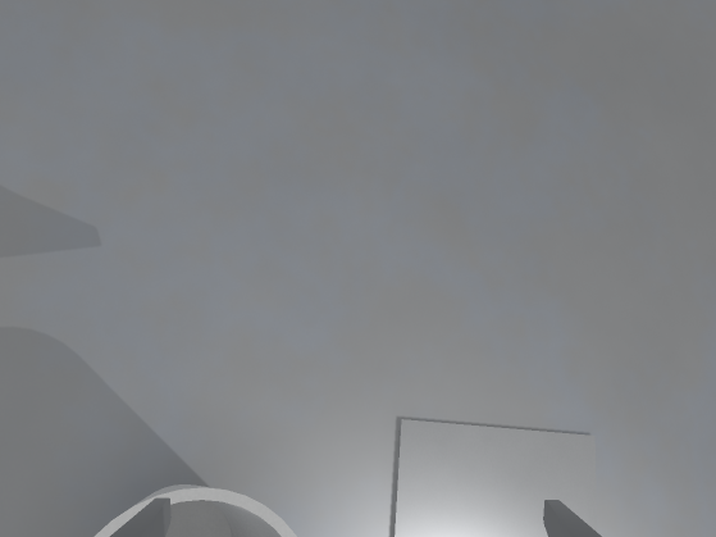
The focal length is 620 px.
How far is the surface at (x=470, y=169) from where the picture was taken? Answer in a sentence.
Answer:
It's 320 mm away.
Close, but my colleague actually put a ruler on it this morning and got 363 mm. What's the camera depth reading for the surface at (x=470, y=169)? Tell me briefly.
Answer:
Depth: 363 mm.
